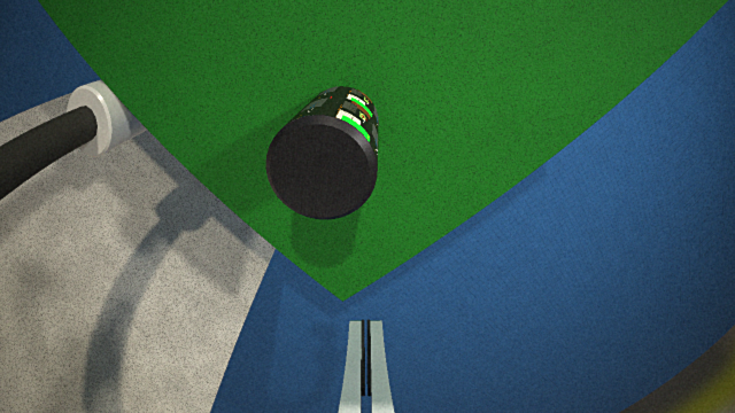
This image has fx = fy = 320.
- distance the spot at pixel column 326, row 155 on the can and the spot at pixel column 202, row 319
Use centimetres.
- Approximately 56.8 cm
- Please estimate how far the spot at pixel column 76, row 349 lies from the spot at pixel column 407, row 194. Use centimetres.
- Approximately 55.3 cm
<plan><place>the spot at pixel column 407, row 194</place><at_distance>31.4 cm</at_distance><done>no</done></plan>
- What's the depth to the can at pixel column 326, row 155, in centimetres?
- Approximately 17.4 cm
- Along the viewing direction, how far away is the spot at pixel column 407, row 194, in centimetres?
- Approximately 32 cm
